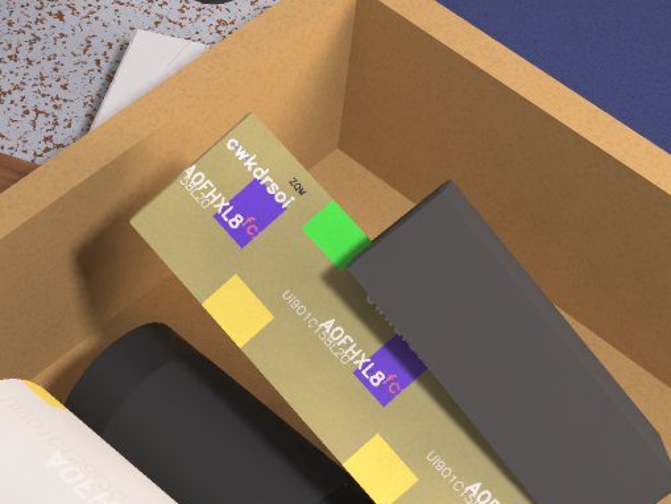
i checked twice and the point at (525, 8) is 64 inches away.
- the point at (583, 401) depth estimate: 16.9 inches.
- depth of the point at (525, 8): 64 inches.
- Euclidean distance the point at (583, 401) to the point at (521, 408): 0.5 inches.
